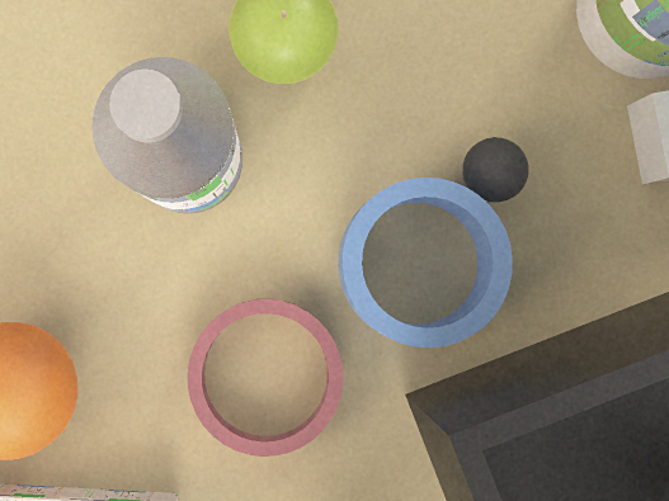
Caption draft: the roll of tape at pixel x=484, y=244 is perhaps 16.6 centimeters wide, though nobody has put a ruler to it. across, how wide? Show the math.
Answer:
Depth ≈ 60.8 cm
Edges: (366, 203), (487, 323)
Apparent size = √((487 - 366)² + (323 - 203)²) = 170 px
Focal length ≈ 1050 px
True size = depth × apparent size / focal length = 60.8 × 170 / 1050 = 9.8 cm
